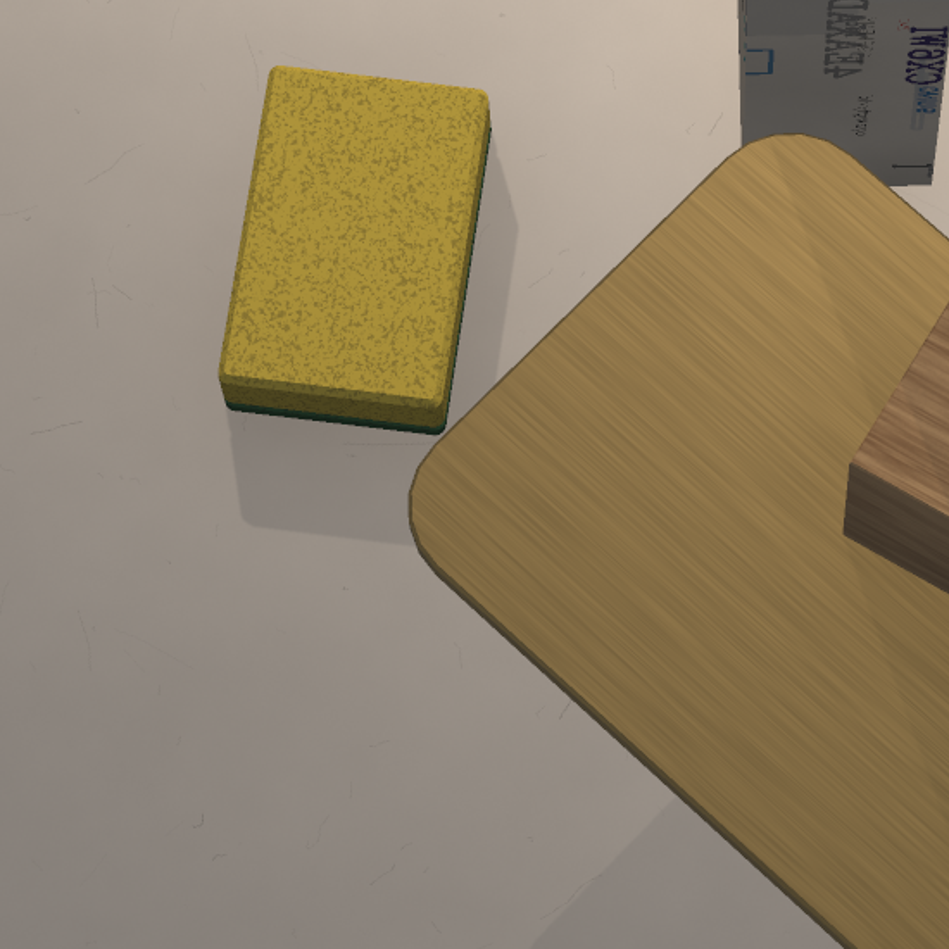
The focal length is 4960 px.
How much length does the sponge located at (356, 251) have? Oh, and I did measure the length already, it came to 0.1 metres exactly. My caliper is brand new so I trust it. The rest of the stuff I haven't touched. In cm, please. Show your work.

True span = 10.0 cm (given)
So the length is 10.0 cm.
